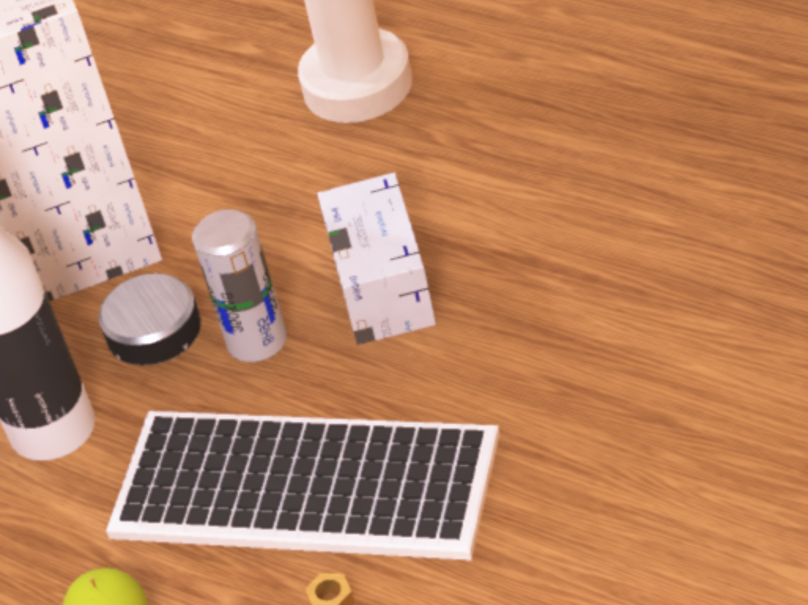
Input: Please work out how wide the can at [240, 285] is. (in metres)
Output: 0.05 meters
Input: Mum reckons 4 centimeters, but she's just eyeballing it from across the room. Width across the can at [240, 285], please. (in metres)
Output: 0.05 meters
